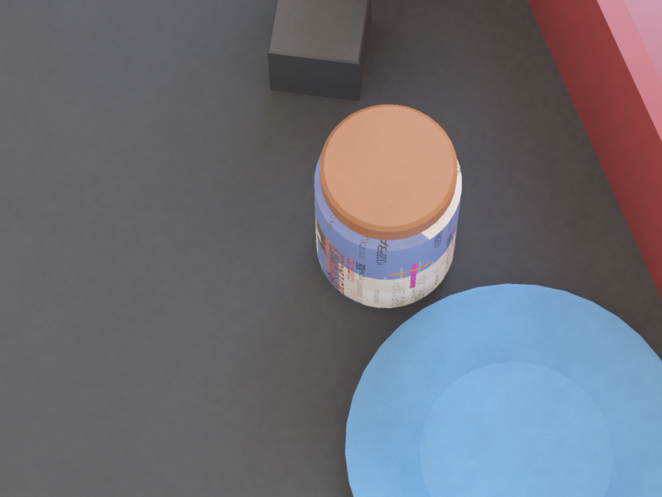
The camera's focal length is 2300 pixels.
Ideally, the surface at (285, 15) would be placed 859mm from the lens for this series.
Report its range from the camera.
Looks like 1175mm.

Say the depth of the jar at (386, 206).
I'd estimate 1073mm.

